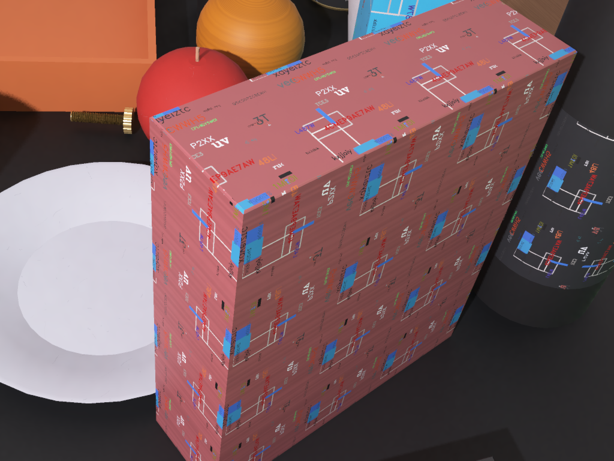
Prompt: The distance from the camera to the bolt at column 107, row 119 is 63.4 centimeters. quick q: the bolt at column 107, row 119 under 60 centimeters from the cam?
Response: no

